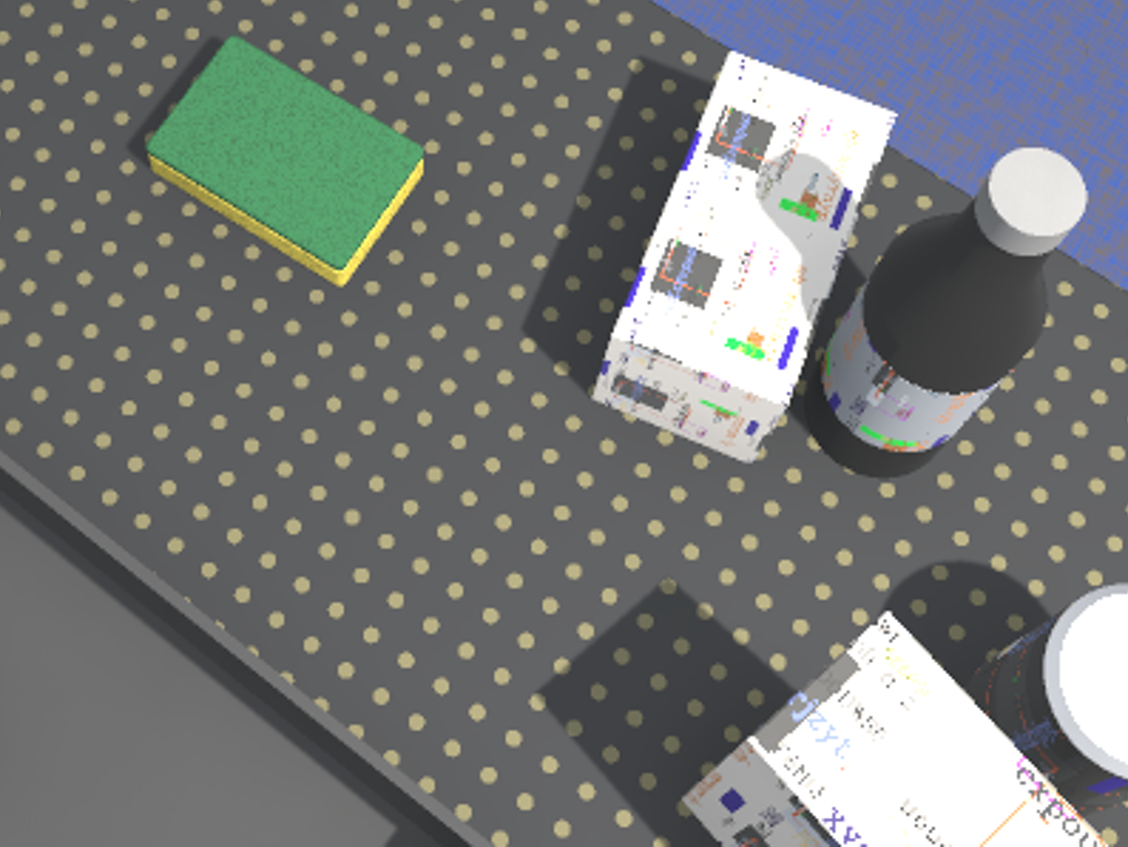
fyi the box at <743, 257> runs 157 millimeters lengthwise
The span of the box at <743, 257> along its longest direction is 157 millimeters.
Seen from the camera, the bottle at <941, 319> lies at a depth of 740 millimeters.
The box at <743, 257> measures 72 millimeters across.
